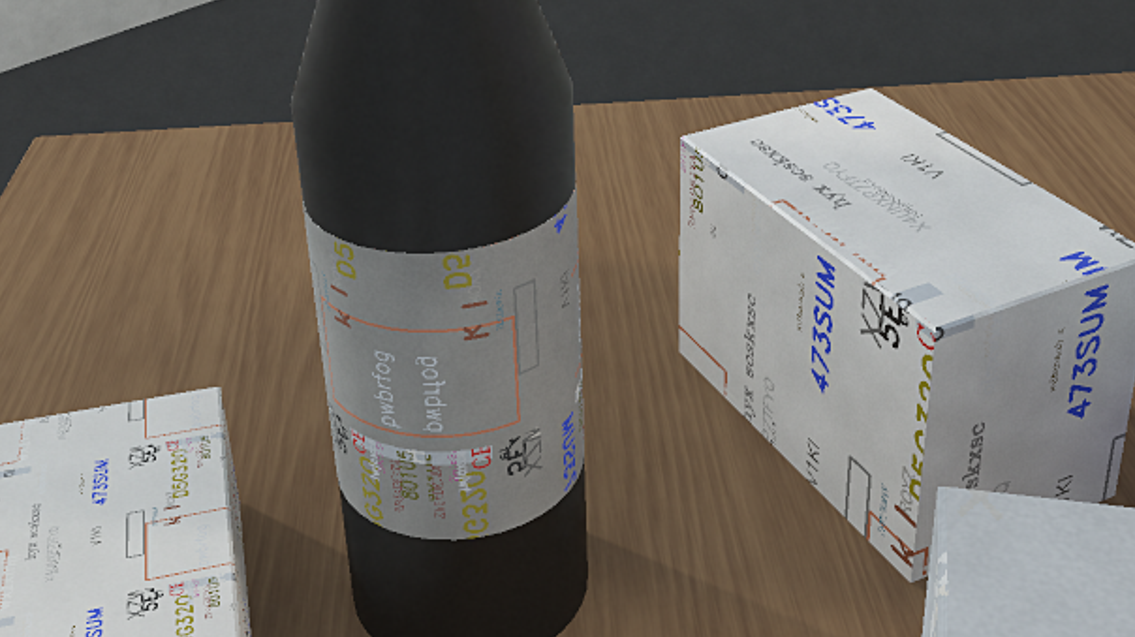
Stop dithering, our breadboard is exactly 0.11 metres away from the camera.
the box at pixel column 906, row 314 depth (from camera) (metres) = 0.341
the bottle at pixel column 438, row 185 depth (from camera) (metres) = 0.287
